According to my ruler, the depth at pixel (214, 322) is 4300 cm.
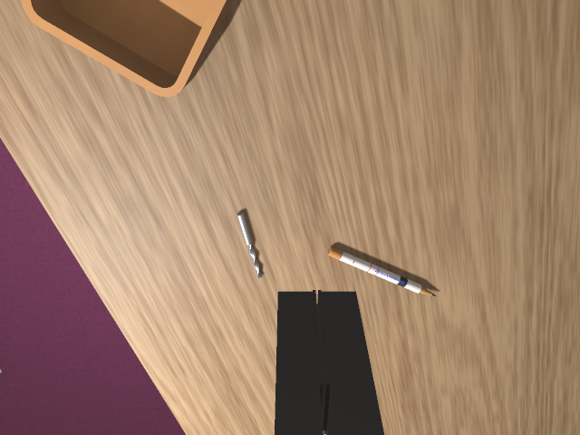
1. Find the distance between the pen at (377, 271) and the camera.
About 40.5 cm.
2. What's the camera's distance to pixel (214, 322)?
I think there's been a mix-up: it looks like 45.2 cm, not 4300 cm.
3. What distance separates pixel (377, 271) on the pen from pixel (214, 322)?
About 17.6 cm.
